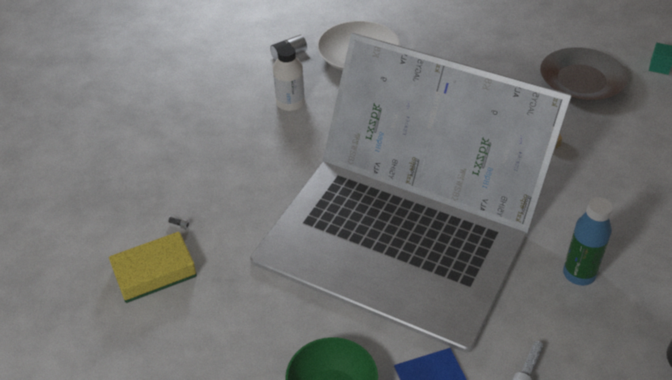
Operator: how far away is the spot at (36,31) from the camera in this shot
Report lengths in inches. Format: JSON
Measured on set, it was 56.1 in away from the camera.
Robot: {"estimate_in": 56.1}
